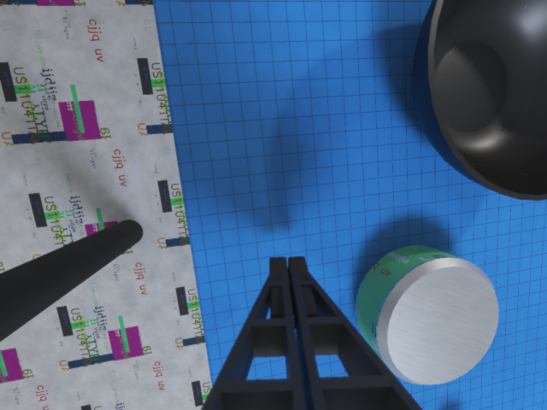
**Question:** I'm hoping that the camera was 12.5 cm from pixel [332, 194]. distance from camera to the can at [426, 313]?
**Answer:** About 14.5 cm from the camera.

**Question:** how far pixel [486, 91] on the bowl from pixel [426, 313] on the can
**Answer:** Roughly 15.4 cm.

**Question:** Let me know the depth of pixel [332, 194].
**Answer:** Looks like 16.3 cm.

